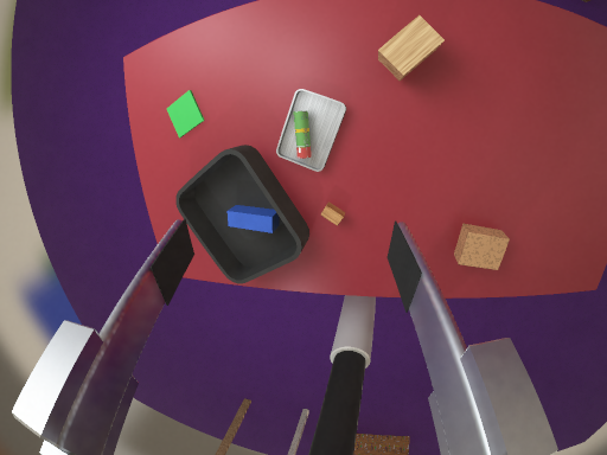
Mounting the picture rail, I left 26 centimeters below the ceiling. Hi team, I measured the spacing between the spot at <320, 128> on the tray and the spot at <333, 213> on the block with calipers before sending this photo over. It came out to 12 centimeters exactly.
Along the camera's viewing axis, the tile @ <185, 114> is 39 centimeters out.
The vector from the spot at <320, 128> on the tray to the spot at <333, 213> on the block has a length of 12 centimeters.
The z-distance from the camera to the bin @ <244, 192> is 42 centimeters.
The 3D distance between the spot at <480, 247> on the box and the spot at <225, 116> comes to 42 centimeters.
